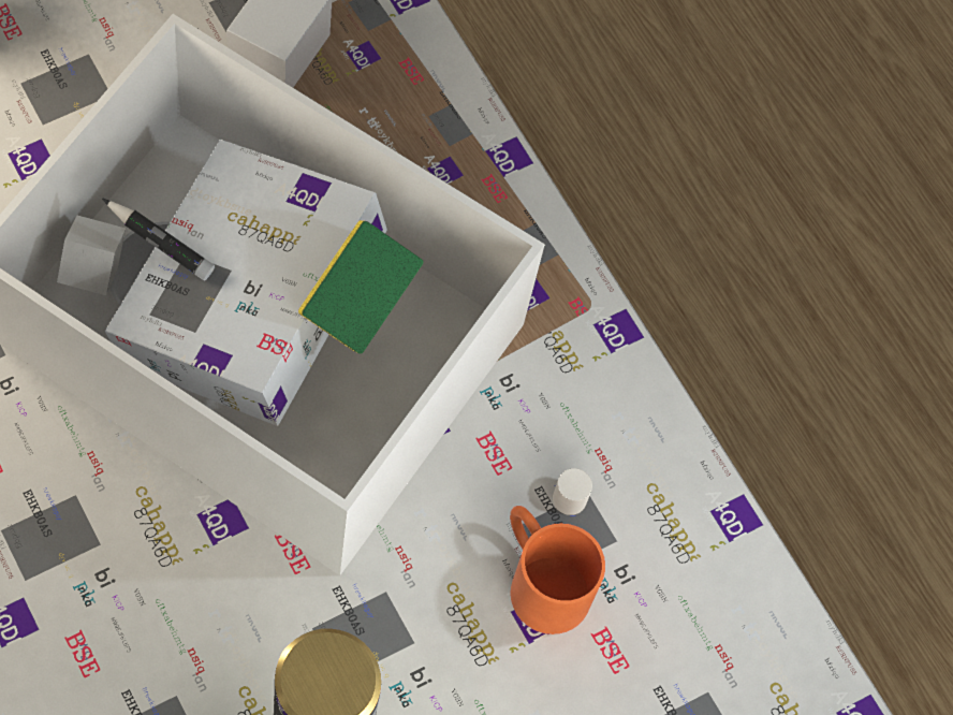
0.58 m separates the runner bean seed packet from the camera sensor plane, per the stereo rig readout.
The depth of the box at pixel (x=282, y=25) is 2.14 m.
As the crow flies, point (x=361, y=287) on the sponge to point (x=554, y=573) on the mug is 0.31 m.
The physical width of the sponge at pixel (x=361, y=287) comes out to 0.07 m.
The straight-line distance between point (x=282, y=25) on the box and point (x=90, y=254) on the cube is 0.31 m.
